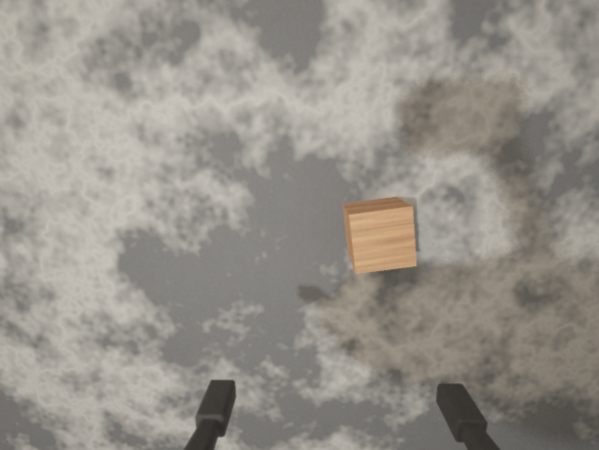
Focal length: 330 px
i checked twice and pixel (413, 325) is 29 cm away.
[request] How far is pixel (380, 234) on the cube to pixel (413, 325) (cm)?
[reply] 11 cm.
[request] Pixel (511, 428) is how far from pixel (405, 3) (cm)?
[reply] 37 cm.
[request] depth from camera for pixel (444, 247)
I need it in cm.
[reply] 27 cm.
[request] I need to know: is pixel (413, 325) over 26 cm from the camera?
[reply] Yep.
